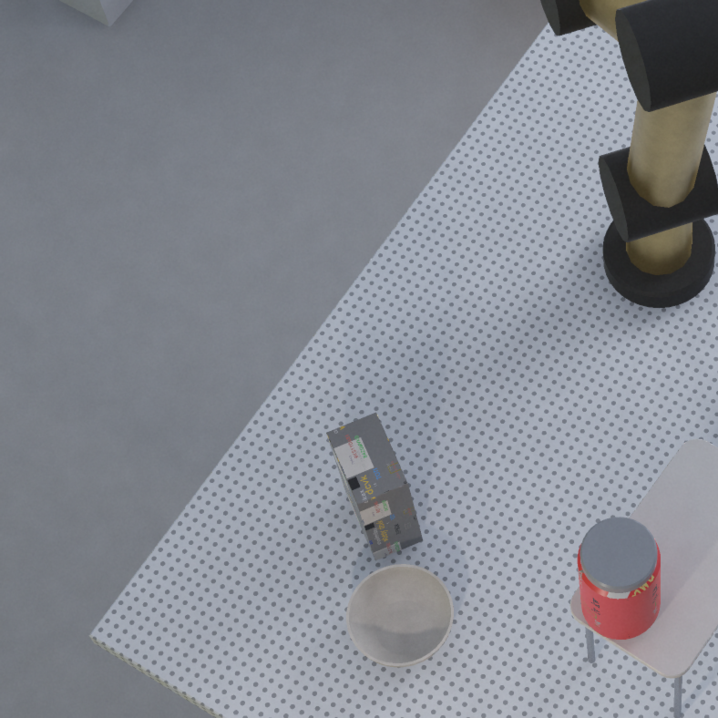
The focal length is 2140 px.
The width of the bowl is 0.12 m.
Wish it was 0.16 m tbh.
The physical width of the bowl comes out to 0.12 m.
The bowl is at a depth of 2.42 m.
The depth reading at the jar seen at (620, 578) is 2.08 m.
